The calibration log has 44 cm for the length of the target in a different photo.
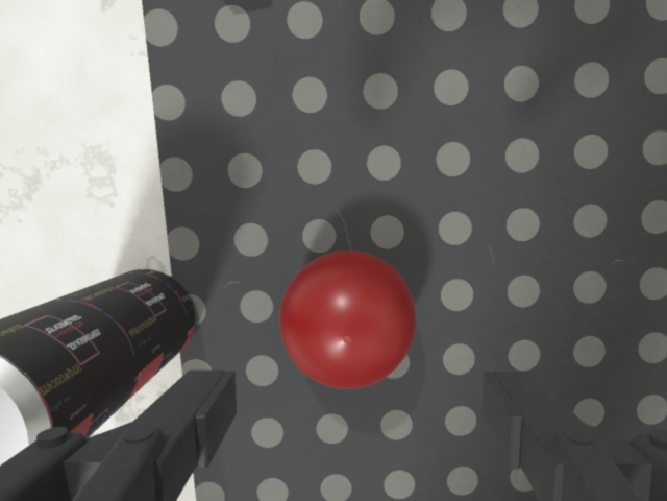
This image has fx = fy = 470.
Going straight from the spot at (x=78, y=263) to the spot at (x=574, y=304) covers 28 cm.
